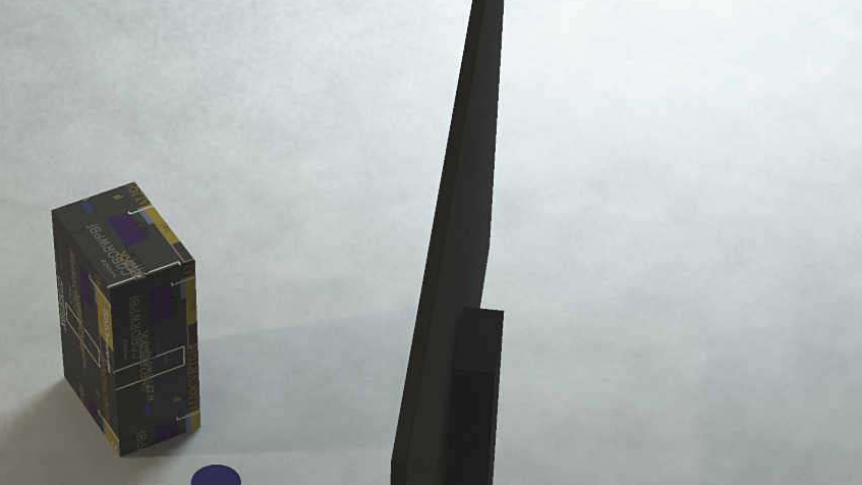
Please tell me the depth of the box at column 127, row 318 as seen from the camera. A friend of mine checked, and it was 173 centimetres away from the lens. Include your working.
Depth = 173.0 cm (as stated)
Answer: 173.0 cm
